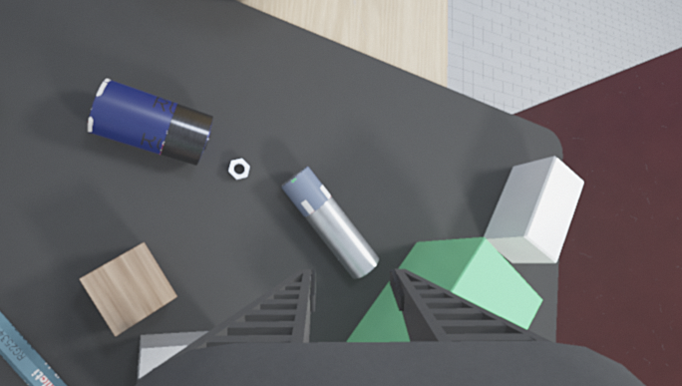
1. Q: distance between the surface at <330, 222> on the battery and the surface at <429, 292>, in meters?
Approximately 0.1 metres.
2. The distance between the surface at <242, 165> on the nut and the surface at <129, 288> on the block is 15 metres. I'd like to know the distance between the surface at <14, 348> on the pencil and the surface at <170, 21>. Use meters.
Approximately 0.17 metres.
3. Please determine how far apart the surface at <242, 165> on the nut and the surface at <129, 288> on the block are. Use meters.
About 0.08 metres, going by the photo. Is 15 metres a typo?
